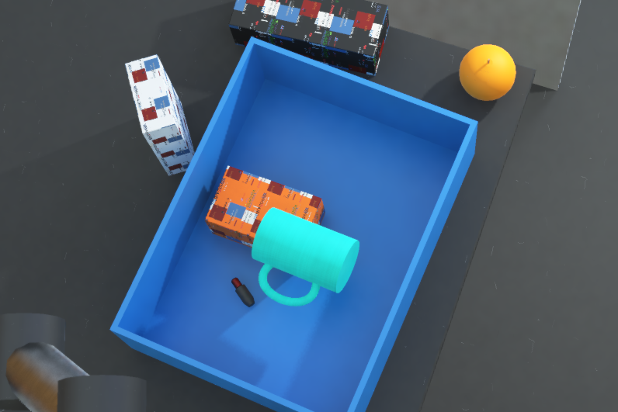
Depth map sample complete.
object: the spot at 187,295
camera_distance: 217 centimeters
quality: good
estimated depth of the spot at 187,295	217 centimeters
